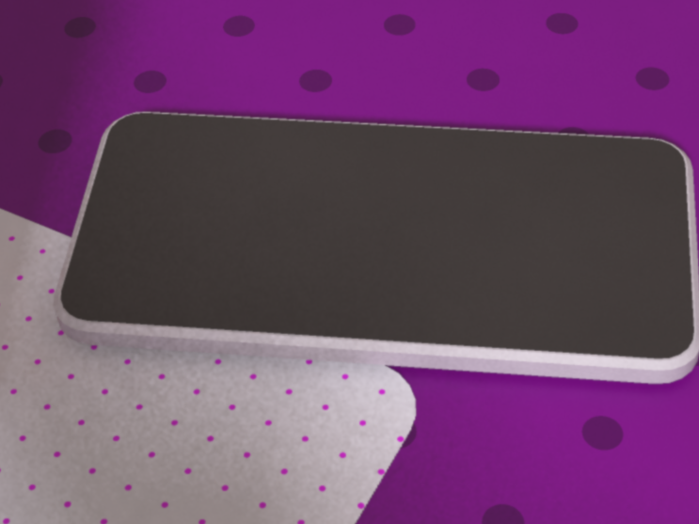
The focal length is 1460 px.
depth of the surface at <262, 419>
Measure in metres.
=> 0.323
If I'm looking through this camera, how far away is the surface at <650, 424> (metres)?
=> 0.32
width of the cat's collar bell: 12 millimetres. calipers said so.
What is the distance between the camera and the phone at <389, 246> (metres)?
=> 0.344
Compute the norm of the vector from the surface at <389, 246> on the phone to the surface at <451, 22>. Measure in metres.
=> 0.092
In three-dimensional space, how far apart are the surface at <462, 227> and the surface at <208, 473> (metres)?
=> 0.085
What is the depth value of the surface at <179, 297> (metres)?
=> 0.336
